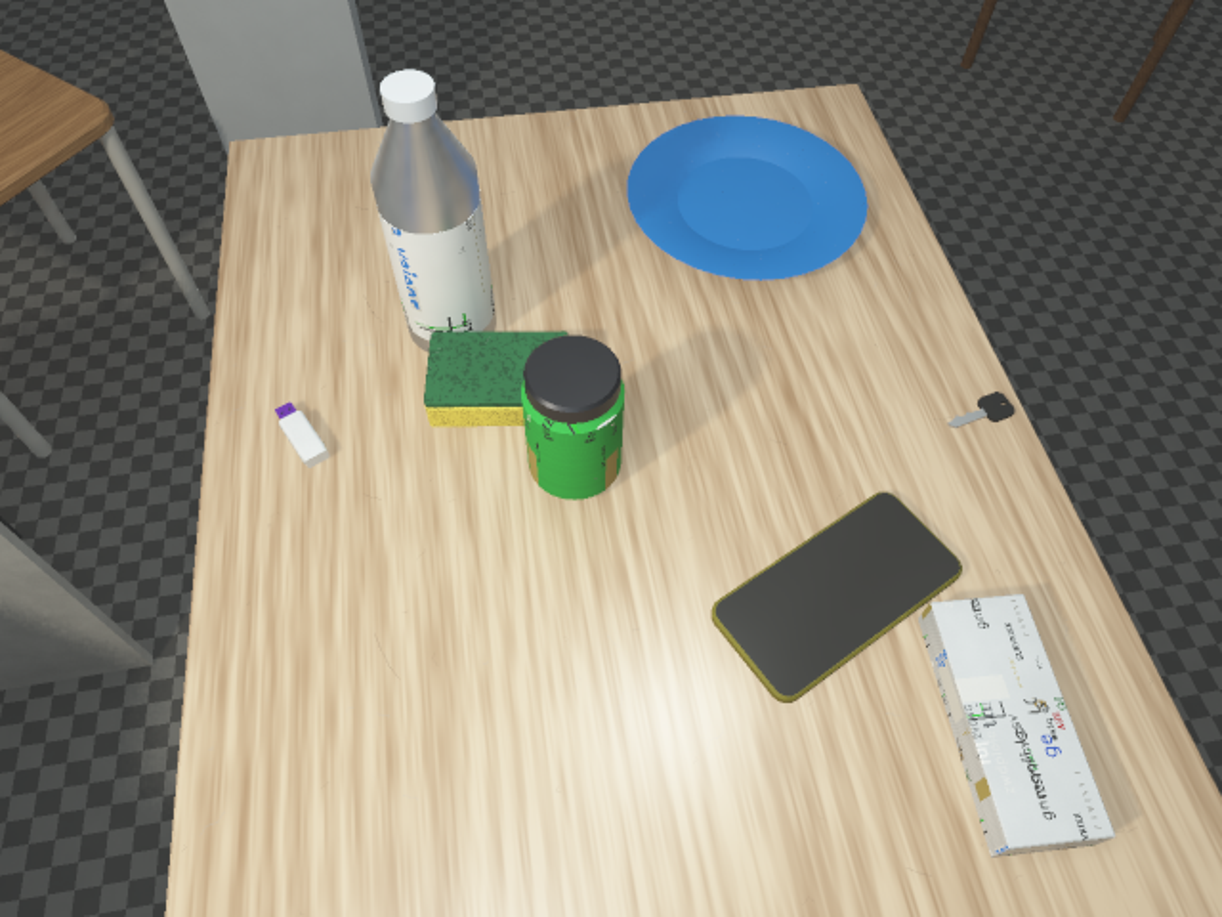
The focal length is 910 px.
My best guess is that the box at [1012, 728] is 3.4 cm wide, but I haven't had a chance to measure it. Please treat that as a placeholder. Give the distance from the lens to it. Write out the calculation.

True size ≈ 6.2 cm
Opposite edges: (957, 741), (1066, 707)
Size in pixels = √((1066 − 957)² + (741 − 707)²) = 114 px
Distance = focal length × true size ÷ size in pixels = 910 × 6.2 ÷ 114 = 49.5 cm
